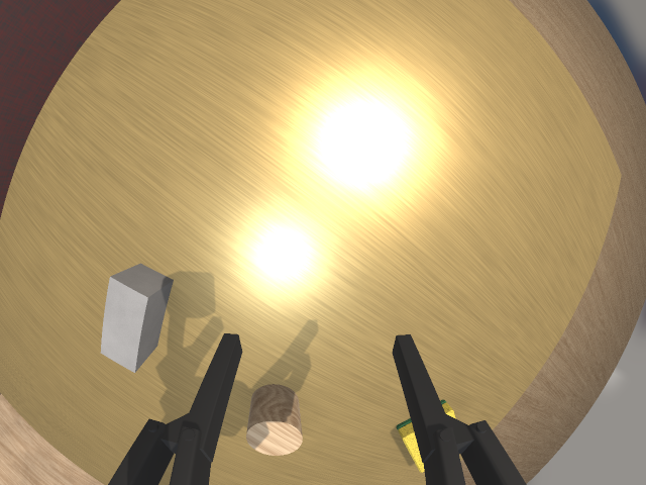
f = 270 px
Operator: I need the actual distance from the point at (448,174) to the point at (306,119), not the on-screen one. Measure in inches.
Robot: It's about 5.5 inches.
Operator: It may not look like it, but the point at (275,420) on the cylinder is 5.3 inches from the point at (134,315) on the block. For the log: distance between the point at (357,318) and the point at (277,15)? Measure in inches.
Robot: Straight line: 11.5 inches.
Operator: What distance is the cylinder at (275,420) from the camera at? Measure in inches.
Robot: It's 7.2 inches away.
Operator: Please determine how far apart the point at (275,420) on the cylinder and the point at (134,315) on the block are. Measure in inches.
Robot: It comes to 5.3 inches.
